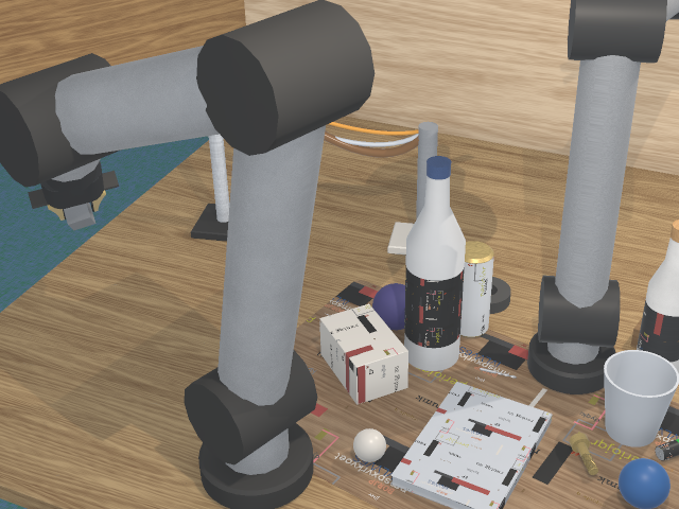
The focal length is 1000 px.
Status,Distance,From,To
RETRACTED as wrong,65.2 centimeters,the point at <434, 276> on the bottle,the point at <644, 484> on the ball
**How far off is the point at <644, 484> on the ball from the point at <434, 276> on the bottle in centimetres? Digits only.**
35.3

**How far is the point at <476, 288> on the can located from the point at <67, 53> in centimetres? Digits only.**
270.4

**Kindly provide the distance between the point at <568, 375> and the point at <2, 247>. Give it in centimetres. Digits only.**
221.8

